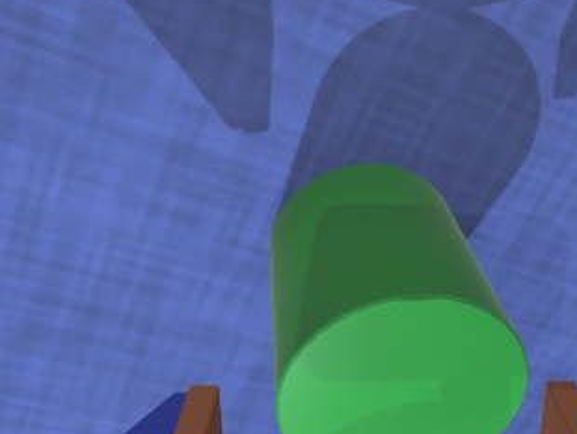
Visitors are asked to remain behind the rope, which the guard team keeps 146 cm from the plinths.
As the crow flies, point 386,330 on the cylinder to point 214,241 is 8 cm.
